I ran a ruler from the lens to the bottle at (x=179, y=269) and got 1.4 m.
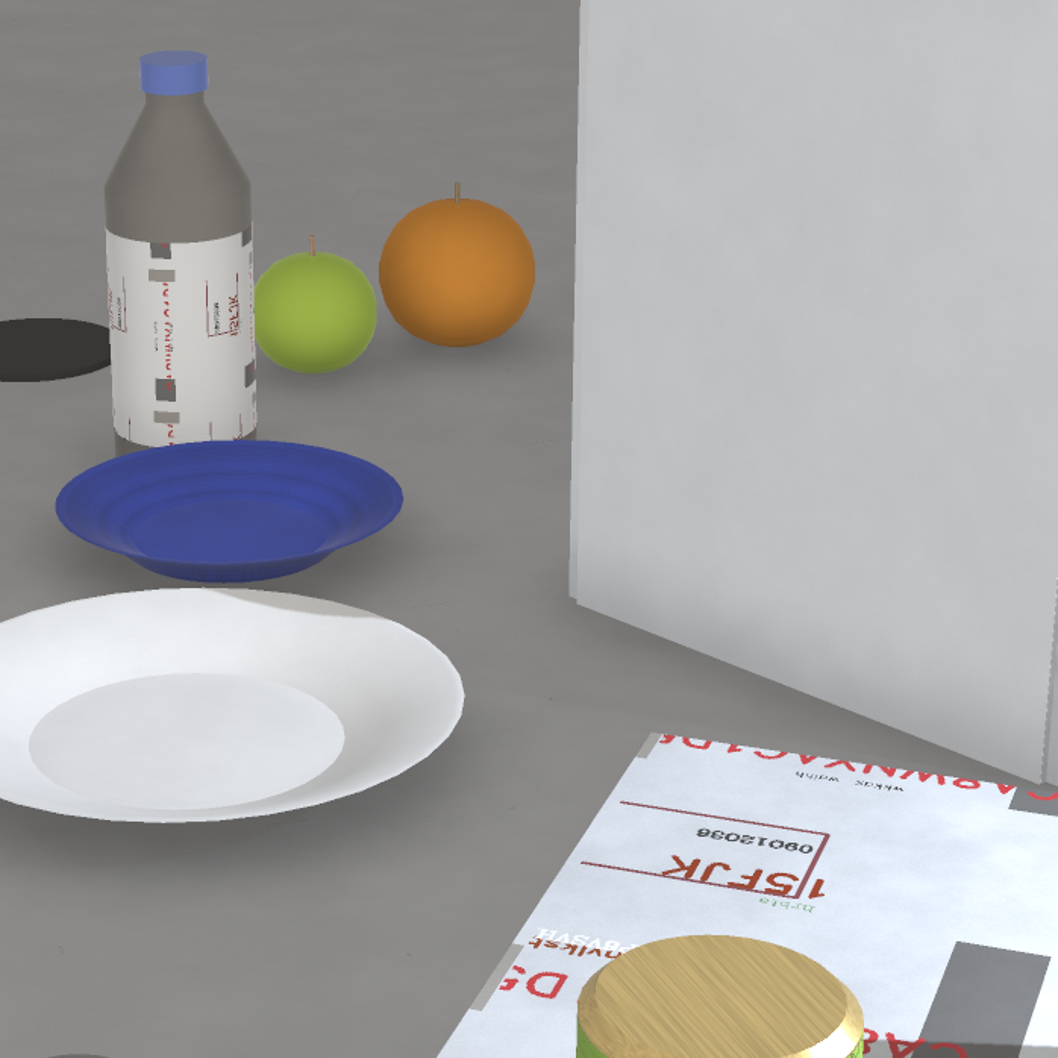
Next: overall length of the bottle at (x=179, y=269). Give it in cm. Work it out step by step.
Distance from the camera = 140.0 cm (from the question)
Opposite edges: (172, 50), (186, 441)
Size in the image = √((186 − 172)² + (441 − 50)²) = 391 px
Focal length ≈ 3030 px
Actual size = distance from the camera × size in the image / focal length = 140.0 × 391 / 3030 = 18.1 cm
